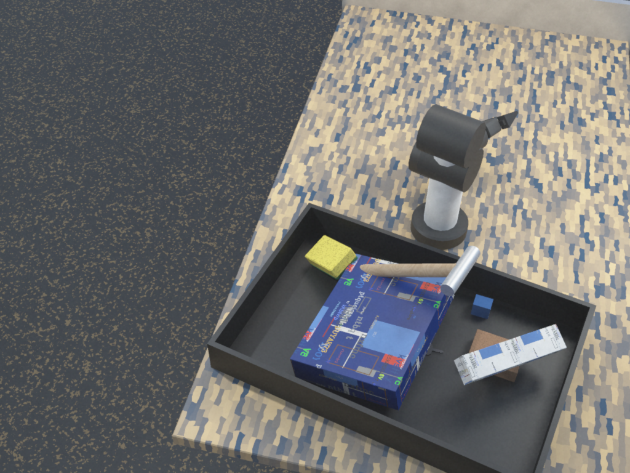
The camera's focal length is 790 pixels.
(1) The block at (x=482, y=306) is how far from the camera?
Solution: ~5 ft.
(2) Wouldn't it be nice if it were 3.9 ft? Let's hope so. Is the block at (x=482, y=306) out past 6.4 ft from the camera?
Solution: No.
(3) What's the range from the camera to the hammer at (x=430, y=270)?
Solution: ~4.7 ft.
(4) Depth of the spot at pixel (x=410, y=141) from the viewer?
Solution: ~6.2 ft.
